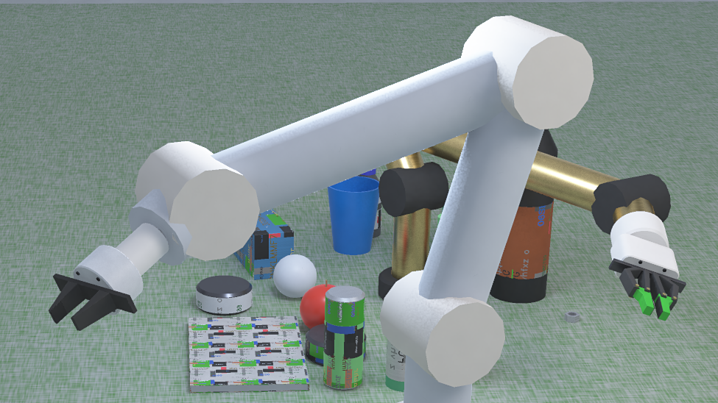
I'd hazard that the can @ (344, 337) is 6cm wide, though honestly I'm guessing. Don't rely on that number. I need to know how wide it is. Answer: 5cm
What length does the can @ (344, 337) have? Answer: 14cm
